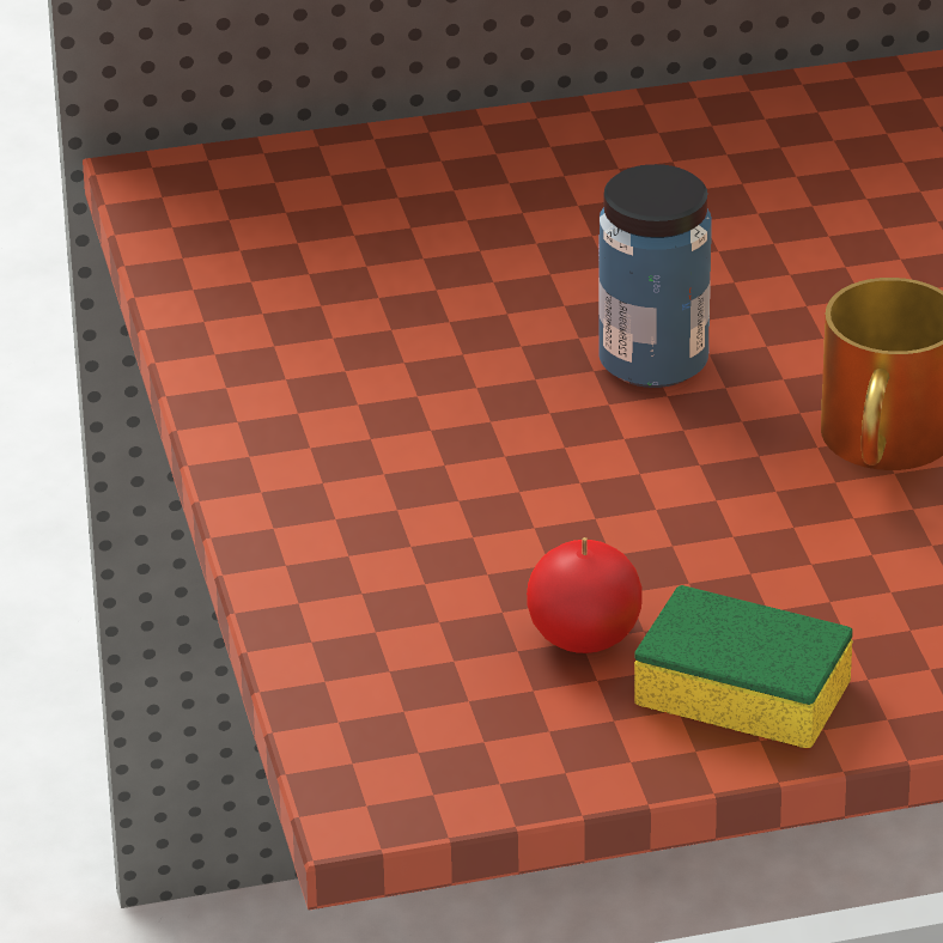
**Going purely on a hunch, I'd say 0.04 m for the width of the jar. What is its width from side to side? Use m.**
0.06 m.

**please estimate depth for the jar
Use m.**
2.65 m.

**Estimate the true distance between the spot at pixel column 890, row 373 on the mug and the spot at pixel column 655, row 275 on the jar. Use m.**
0.16 m.

